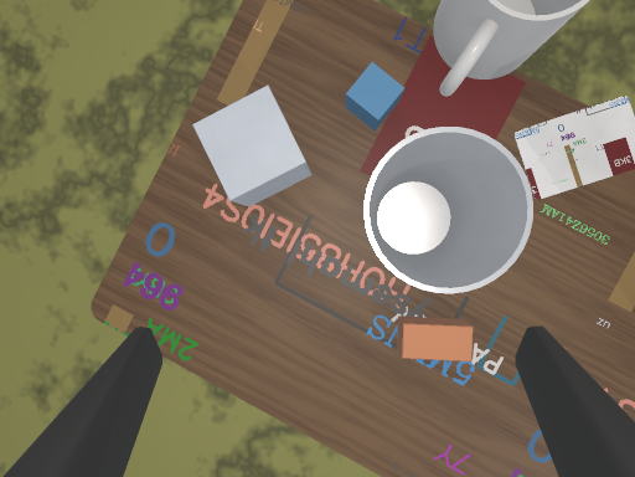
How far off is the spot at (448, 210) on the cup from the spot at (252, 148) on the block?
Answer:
Somewhere around 15.1 centimeters.
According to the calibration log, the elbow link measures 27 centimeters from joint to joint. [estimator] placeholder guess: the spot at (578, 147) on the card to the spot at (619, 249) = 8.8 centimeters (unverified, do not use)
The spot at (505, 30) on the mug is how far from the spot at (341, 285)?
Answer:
Around 19.6 centimeters.
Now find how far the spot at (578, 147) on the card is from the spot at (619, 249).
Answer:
8.1 centimeters or so.
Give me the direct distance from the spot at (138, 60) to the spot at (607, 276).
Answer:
Approximately 39.7 centimeters.
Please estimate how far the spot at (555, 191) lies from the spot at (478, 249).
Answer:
Around 10.5 centimeters, point to point.
